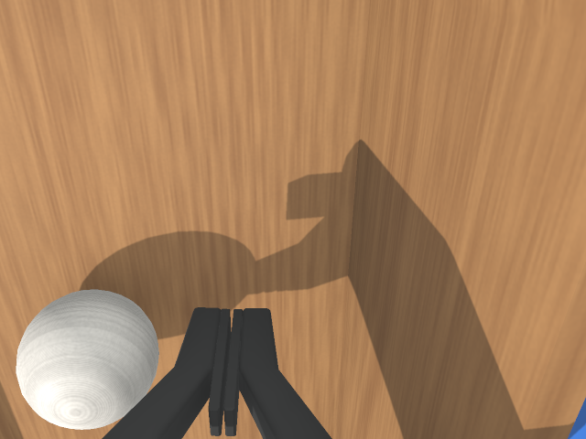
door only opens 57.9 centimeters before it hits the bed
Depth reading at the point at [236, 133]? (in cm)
12.1 centimeters.
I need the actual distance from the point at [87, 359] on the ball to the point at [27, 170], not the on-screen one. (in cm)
4.8 centimeters.
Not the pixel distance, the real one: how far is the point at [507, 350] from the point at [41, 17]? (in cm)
10.7 centimeters.
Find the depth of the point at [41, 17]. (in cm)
10.2 centimeters.
